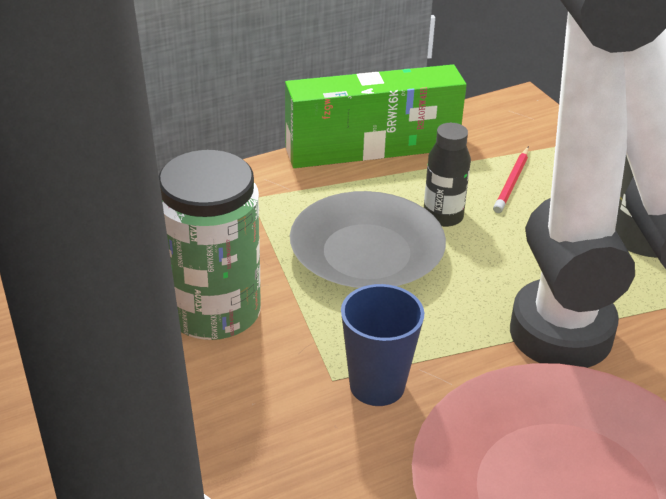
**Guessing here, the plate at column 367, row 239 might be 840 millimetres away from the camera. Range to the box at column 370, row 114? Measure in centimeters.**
The box at column 370, row 114 has a depth from the camera of 117 cm.

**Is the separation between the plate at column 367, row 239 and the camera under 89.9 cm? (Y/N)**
N

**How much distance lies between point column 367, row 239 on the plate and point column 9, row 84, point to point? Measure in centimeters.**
The segment joining point column 367, row 239 on the plate and point column 9, row 84 has a length of 70.9 cm.

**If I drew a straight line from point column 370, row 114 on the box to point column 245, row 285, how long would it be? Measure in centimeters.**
Between point column 370, row 114 on the box and point column 245, row 285, the distance is 30.1 cm.

